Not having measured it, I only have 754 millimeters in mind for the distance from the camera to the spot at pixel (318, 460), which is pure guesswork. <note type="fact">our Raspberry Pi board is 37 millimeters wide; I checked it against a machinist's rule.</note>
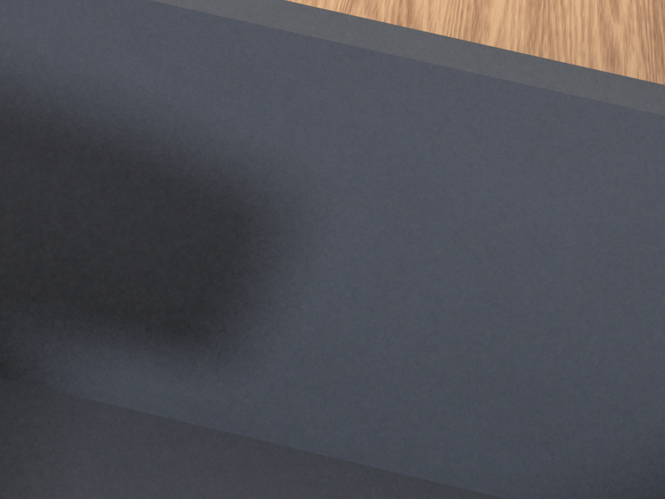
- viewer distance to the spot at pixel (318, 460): 306 millimeters
